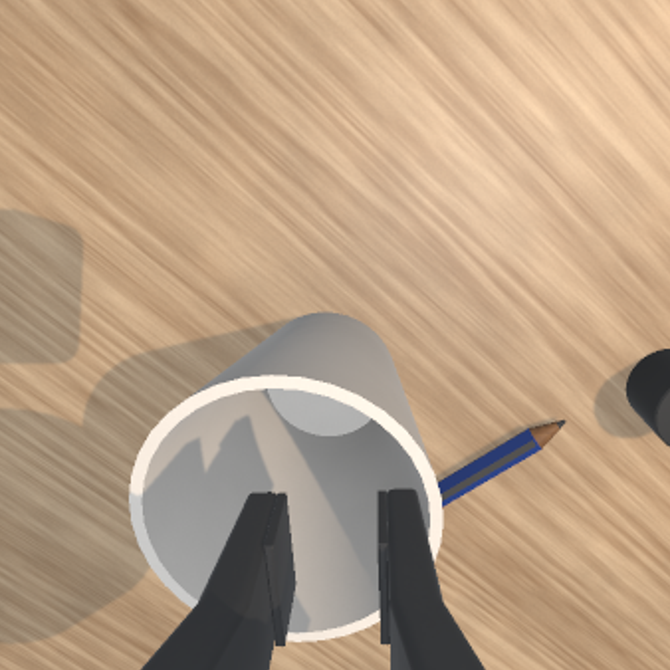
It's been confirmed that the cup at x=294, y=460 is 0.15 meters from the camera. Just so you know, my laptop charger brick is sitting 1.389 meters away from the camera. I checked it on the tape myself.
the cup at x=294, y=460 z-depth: 0.15 meters
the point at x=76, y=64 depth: 0.144 meters
